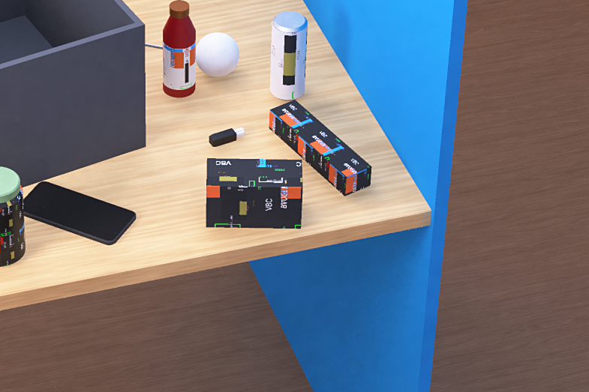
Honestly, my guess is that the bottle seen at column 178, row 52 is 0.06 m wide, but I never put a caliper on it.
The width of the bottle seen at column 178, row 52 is 0.05 m.
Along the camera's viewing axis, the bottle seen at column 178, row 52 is 3.44 m out.
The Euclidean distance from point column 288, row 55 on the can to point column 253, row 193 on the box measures 0.31 m.
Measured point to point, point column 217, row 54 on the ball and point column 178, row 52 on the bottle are 0.08 m apart.
